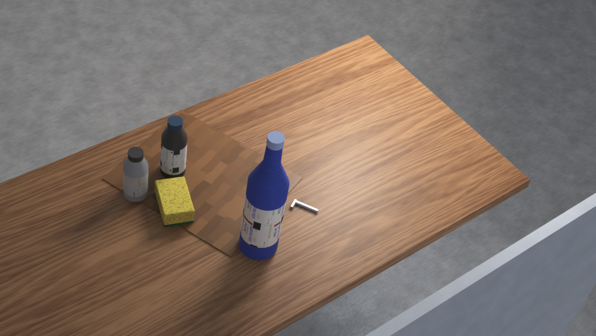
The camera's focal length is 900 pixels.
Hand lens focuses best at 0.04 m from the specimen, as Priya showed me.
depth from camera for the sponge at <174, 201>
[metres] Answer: 1.76 m
